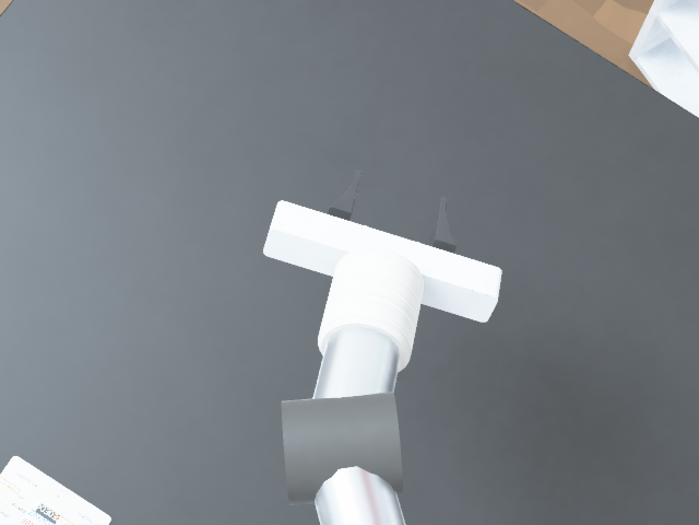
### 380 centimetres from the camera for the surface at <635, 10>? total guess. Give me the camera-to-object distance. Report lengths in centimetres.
about 190.6 centimetres

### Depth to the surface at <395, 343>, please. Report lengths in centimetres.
about 84.2 centimetres

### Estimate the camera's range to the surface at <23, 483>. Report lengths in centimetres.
about 105.5 centimetres

